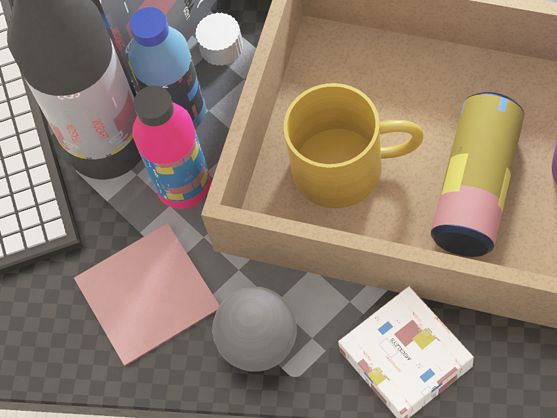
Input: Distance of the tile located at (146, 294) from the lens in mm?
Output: 1090 mm
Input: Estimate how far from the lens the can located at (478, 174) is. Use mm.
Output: 1049 mm
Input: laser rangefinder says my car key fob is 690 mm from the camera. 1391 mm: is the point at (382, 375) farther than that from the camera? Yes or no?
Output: No
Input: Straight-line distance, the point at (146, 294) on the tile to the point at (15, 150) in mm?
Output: 186 mm
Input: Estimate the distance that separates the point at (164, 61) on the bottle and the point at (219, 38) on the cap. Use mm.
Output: 120 mm
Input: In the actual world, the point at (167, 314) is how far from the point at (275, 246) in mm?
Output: 111 mm
